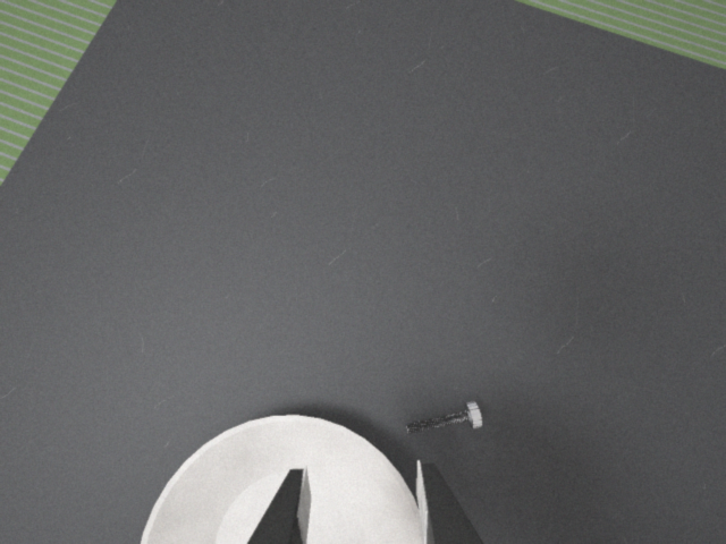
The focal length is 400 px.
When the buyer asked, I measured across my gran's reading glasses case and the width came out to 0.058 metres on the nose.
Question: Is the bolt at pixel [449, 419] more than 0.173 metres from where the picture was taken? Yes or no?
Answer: yes

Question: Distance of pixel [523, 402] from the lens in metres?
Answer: 0.24 metres

